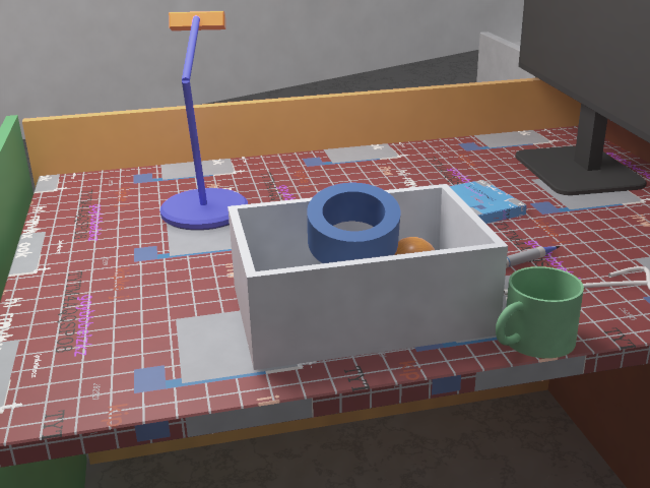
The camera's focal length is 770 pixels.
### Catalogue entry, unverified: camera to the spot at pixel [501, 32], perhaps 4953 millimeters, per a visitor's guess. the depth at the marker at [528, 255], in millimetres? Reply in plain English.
About 1093 millimeters from the camera.

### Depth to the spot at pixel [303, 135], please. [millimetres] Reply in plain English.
The spot at pixel [303, 135] sits about 1541 millimeters away.

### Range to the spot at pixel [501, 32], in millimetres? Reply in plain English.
The camera is 5738 millimeters from the spot at pixel [501, 32].

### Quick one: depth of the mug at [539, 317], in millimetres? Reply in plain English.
Close to 866 millimeters.

